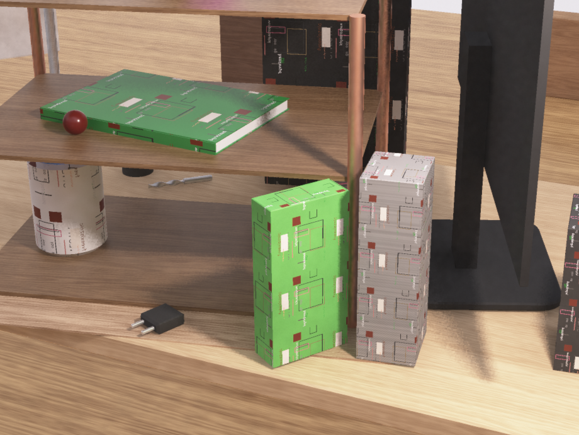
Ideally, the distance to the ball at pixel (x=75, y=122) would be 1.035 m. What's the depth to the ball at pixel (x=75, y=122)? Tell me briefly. Seen from the camera, the ball at pixel (x=75, y=122) lies at a depth of 1.292 m.
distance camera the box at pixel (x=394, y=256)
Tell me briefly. The z-distance from the camera to the box at pixel (x=394, y=256) is 1.141 m.
